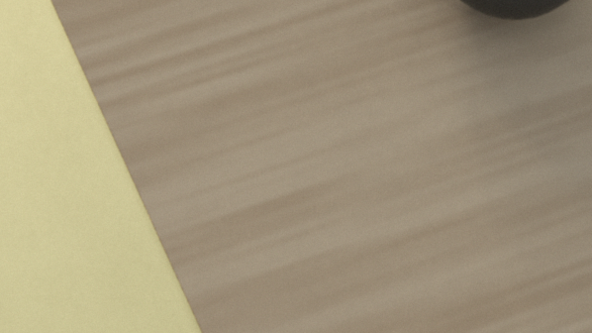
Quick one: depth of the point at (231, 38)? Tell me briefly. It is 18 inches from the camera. 18 inches.
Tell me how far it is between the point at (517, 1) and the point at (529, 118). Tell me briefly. Straight line: 1.1 inches.
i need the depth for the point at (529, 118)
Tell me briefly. The depth is 17.7 inches.
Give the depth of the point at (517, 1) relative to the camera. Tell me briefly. The camera is 17.4 inches from the point at (517, 1).
